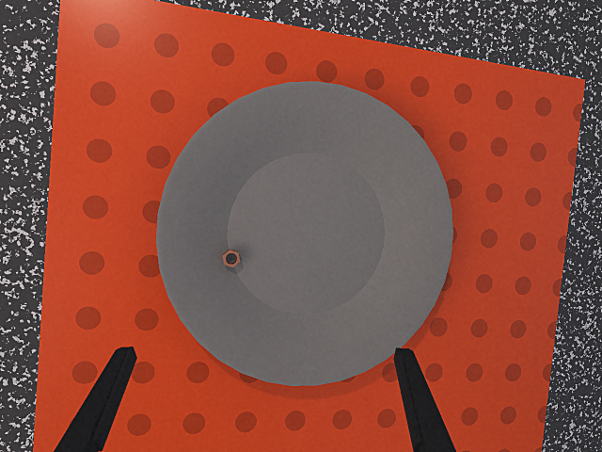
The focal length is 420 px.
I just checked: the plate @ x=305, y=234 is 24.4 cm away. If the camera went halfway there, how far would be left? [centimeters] 12.2
